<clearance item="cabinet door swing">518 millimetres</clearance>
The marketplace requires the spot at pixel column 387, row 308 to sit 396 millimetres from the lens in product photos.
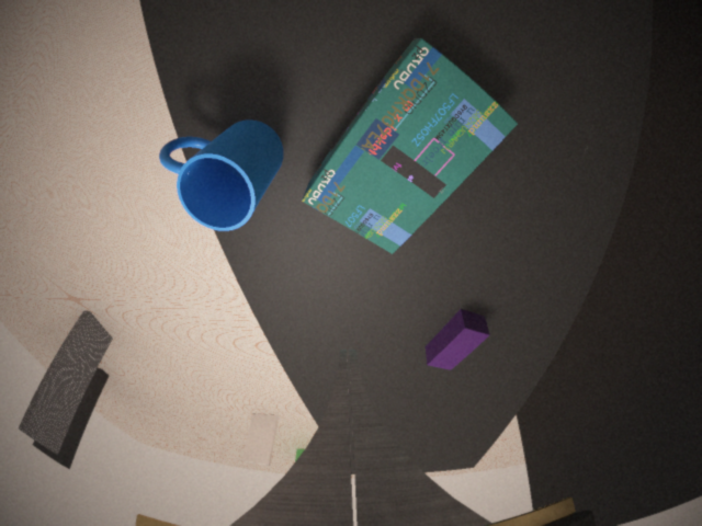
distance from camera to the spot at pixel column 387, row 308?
Approximately 420 millimetres.
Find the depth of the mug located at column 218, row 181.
276 millimetres, roughly.
